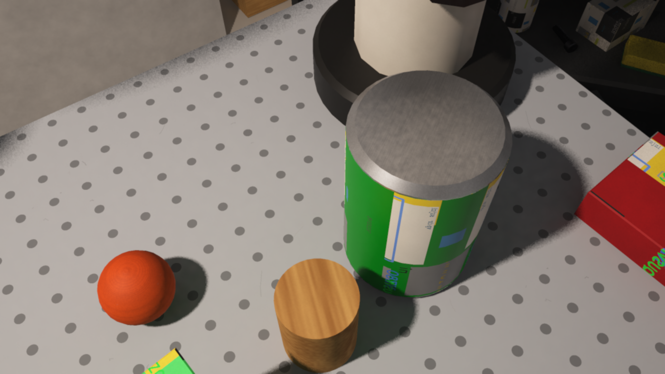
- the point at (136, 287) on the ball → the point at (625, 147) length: 31.8 cm
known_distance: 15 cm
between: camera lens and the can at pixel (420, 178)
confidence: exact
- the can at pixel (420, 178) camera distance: 15 cm
